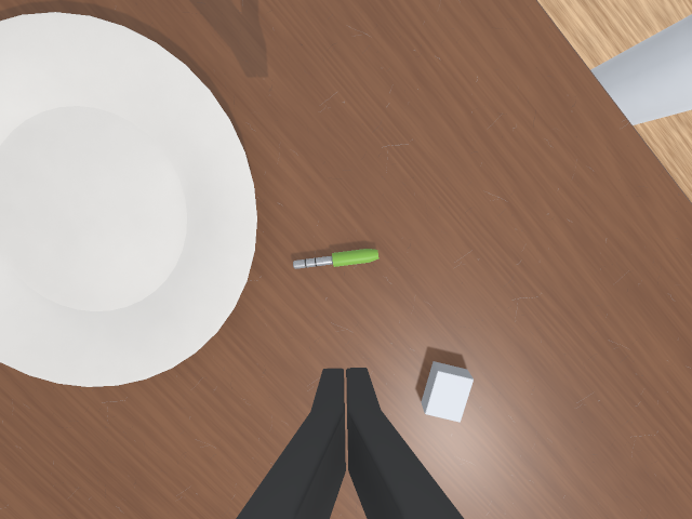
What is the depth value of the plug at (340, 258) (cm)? 28 cm
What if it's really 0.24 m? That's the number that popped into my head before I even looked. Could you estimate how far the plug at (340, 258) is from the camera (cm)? 28 cm
